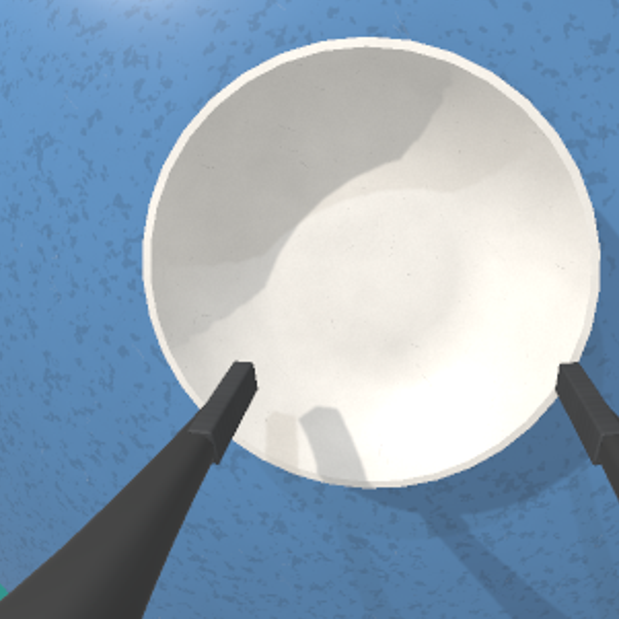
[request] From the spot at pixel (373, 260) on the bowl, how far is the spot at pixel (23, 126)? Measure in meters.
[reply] 0.172 meters
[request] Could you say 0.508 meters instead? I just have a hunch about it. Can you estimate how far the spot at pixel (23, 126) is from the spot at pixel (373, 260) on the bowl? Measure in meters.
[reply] 0.172 meters
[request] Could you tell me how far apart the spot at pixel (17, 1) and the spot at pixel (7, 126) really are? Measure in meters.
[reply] 0.063 meters
